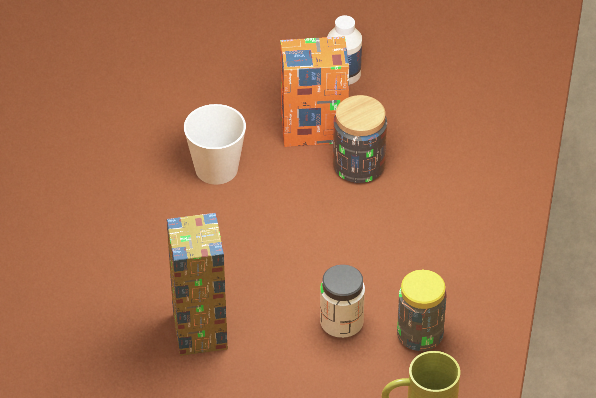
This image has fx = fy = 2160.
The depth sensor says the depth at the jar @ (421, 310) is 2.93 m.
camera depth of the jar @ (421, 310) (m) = 2.93
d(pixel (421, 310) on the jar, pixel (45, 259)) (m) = 0.56
